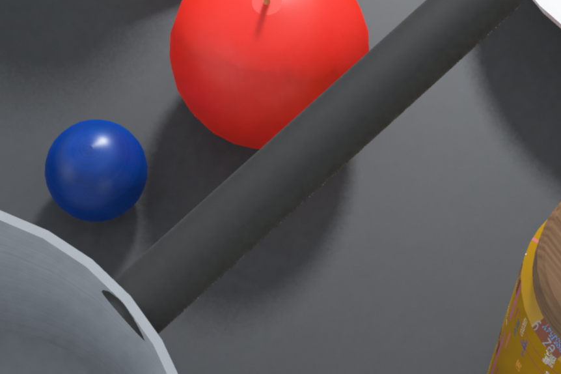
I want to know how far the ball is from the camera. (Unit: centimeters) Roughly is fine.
Approximately 58 cm
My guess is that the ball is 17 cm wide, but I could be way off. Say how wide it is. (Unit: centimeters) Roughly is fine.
Approximately 4 cm
